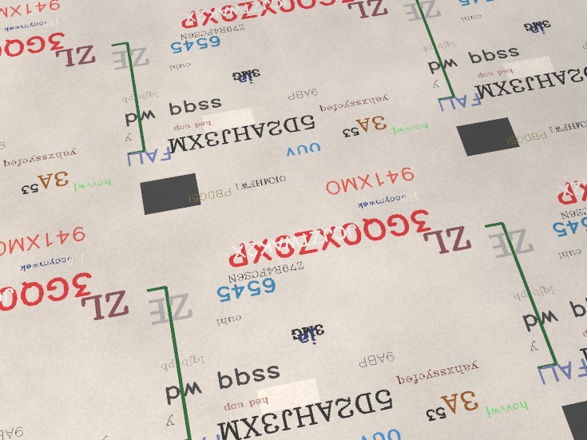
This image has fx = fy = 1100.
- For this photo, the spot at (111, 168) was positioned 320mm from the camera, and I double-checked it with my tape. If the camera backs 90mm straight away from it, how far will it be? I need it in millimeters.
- That comes to 410mm.
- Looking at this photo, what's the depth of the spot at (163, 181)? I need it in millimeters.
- Depth: 316mm.
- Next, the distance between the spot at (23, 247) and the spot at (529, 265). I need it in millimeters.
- 138mm
